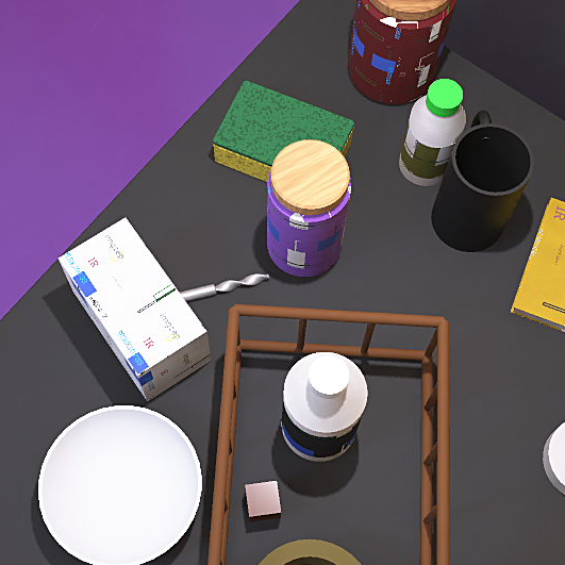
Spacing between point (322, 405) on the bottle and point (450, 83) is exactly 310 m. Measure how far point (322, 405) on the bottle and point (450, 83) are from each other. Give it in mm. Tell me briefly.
Roughly 310 millimeters. The 310 m figure must have the wrong number or unit.
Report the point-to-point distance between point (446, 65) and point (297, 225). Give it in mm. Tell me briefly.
About 302 millimeters.
